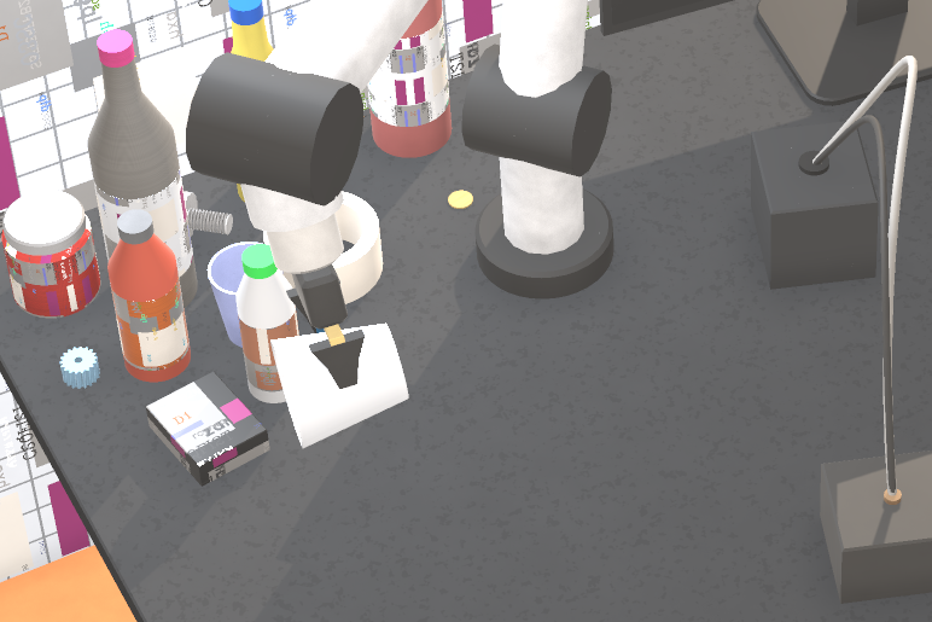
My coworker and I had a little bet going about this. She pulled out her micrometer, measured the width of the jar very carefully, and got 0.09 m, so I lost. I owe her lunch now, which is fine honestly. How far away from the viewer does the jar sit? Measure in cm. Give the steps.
Real size: about 9.0 cm (given)
Endpoints: (6, 262), (94, 245)
Size in pixels = sqrt((94 - 6)^2 + (262 - 245)^2) = 90 px
Focal length: about 3470 px
Depth = focal length * real size / size in pixels = 3470 * 9.0 / 90 = 347.0 cm
